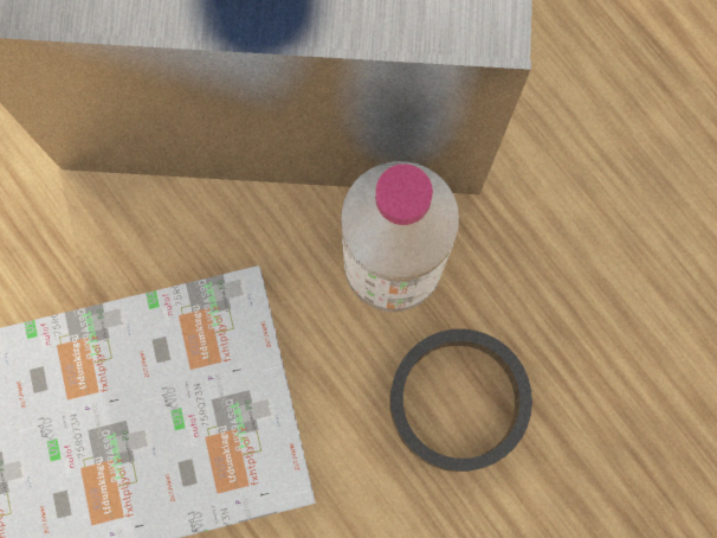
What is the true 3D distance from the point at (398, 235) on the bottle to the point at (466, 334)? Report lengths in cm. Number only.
14.8
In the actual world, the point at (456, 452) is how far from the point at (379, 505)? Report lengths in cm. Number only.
6.2
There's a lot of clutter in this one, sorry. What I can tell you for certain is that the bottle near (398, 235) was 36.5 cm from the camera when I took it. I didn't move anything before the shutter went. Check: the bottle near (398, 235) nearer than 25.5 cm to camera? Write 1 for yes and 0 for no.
0
